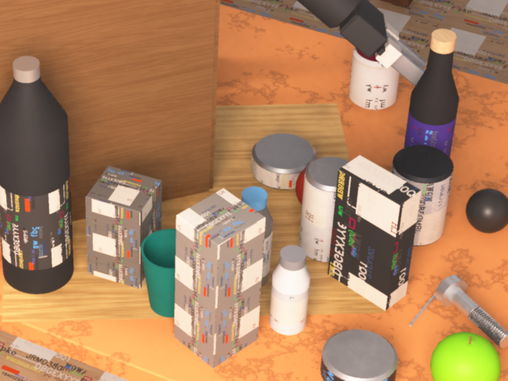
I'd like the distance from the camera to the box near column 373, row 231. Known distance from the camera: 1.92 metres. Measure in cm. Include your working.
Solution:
Depth ≈ 192.0 cm (given)
No estimate is needed, so the answer is 192.0 cm.
